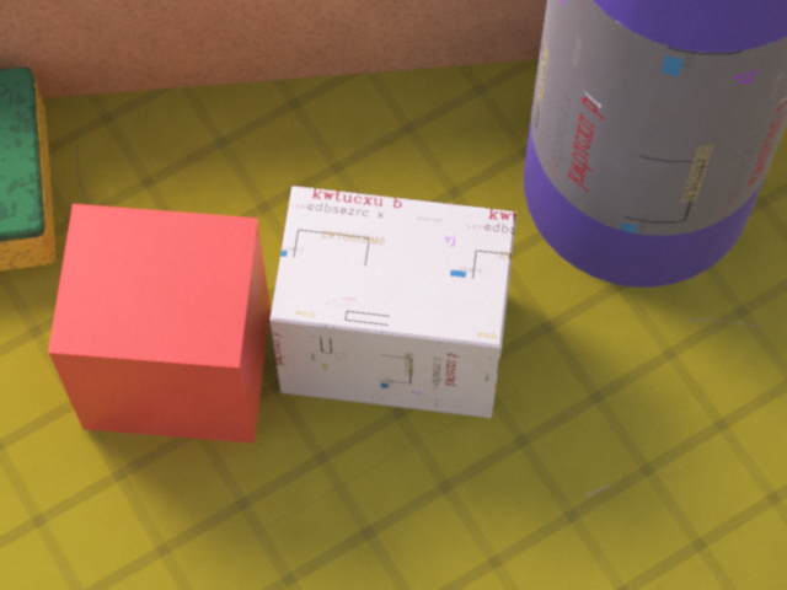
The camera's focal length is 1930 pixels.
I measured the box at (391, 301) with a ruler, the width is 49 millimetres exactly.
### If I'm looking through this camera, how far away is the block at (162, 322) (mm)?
403

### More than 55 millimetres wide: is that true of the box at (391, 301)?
No.

